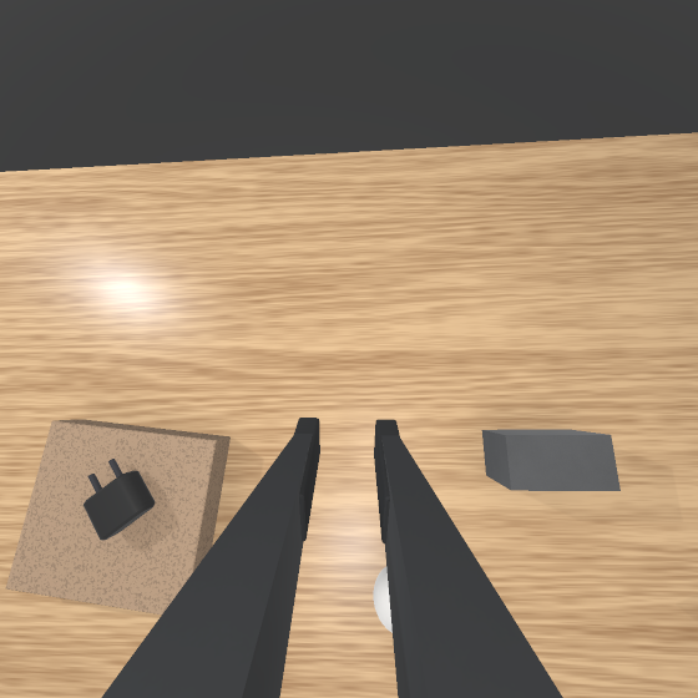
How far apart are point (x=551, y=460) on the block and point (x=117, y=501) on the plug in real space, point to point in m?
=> 0.32 metres
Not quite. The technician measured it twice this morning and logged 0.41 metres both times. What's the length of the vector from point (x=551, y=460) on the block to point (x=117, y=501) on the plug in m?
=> 0.41 metres
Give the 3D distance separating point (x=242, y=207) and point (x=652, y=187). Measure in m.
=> 0.54 metres
